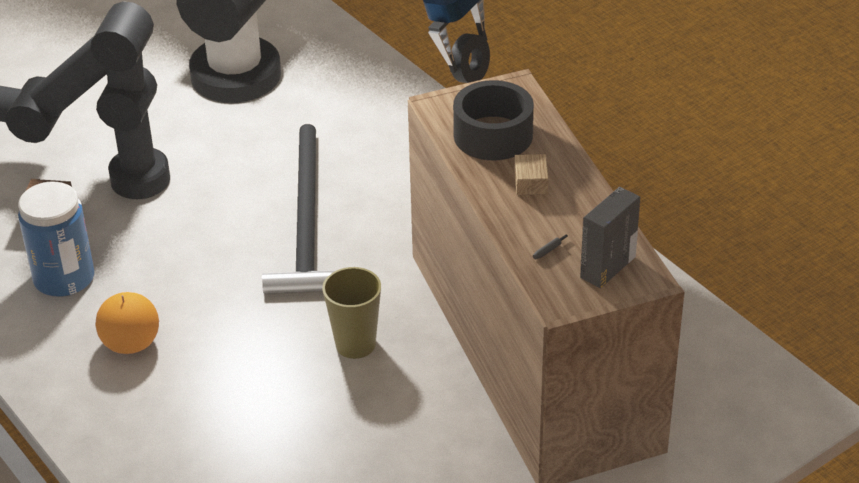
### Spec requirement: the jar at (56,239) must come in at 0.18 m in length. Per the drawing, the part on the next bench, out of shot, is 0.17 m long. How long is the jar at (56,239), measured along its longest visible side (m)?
about 0.15 m

